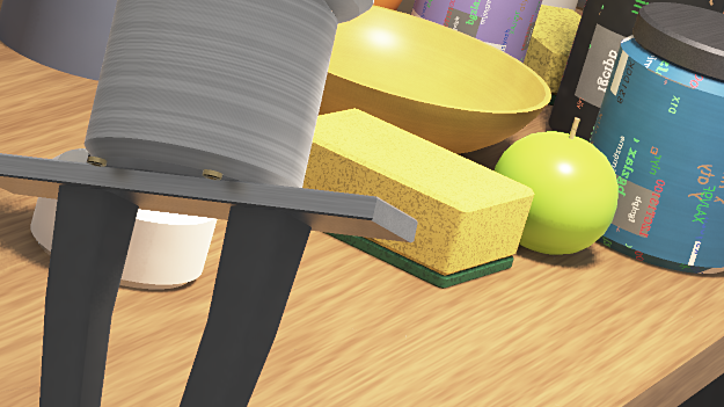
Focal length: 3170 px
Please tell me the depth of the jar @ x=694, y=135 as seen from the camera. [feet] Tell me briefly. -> 4.9 feet.
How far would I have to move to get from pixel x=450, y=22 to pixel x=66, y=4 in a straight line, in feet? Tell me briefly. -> I'd say 0.8 feet.
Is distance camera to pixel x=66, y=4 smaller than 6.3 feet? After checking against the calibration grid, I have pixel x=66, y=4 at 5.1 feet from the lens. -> Yep.
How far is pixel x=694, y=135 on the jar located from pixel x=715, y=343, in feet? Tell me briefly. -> 0.4 feet
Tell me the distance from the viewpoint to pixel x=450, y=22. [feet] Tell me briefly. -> Depth: 5.6 feet.
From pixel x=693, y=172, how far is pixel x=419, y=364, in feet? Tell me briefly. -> Straight line: 0.8 feet.
